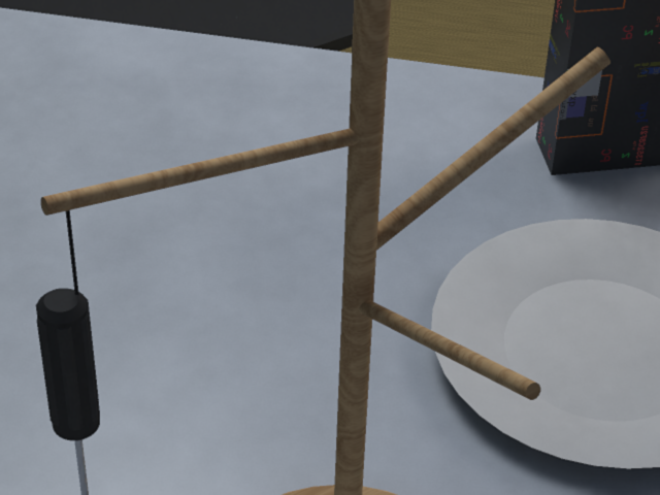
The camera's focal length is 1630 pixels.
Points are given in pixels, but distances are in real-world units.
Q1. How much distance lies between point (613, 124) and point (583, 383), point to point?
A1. They're about 0.205 meters apart.

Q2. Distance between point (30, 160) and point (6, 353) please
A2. My estimate is 0.179 meters.

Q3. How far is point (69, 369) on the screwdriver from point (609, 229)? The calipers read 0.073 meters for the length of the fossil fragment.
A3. Somewhere around 0.516 meters.

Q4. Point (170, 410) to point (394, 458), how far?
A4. ~0.13 meters

